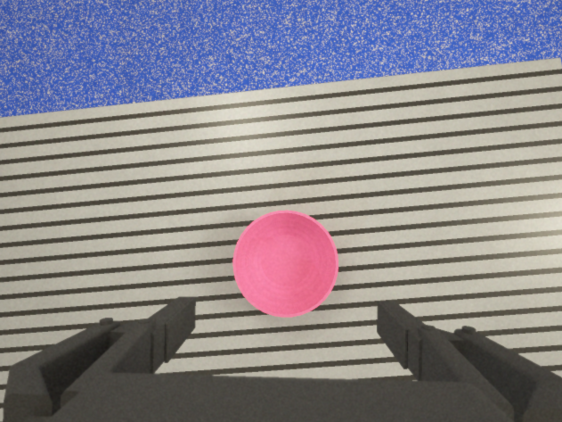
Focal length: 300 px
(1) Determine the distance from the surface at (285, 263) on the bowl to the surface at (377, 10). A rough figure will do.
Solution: Roughly 50 inches in a straight line.
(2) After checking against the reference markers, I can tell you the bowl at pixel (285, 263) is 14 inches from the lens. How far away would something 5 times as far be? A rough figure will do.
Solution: That would be 70 inches.
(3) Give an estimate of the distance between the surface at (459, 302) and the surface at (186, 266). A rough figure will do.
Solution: I get 13 inches.
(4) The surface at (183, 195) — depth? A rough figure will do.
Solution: 15 inches from the camera.
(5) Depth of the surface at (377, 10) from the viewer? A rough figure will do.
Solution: It's 46 inches away.
